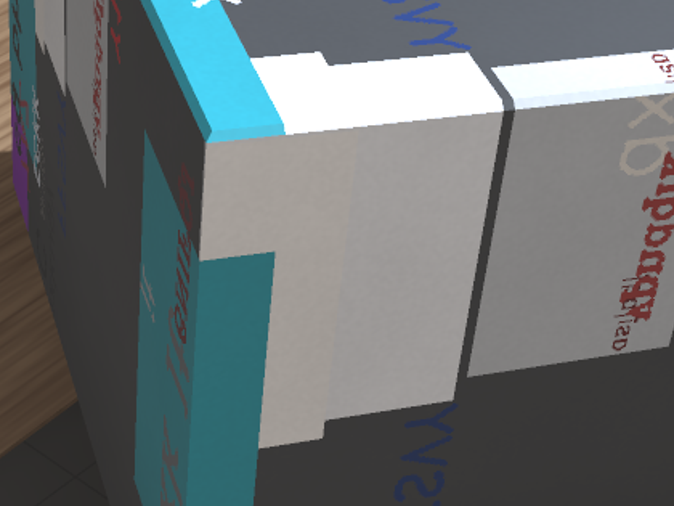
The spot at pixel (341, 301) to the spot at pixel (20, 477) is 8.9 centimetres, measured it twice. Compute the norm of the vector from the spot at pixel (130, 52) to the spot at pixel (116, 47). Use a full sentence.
The distance from the spot at pixel (130, 52) to the spot at pixel (116, 47) is 0.8 centimetres.
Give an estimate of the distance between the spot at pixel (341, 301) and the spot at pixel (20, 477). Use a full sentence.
The 3D distance between the spot at pixel (341, 301) and the spot at pixel (20, 477) comes to 8.9 centimetres.
